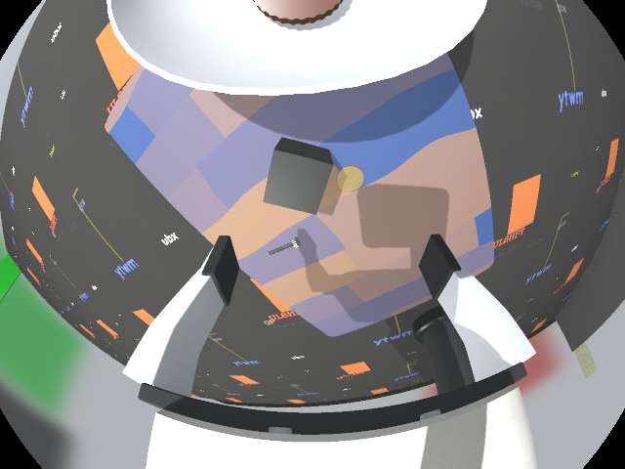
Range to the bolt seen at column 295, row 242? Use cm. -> 19.6
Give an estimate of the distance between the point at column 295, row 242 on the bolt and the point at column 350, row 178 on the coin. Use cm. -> 7.3
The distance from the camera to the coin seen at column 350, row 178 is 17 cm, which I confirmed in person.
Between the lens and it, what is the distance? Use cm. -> 17
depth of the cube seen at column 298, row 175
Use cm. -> 13.3
